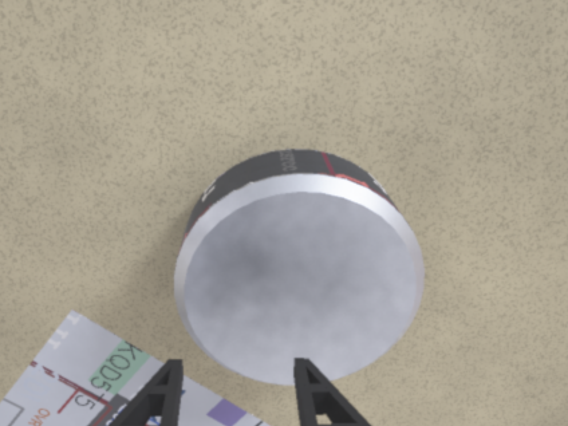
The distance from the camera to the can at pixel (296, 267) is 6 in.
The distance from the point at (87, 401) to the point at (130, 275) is 3 in.
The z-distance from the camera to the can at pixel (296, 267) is 6 in.
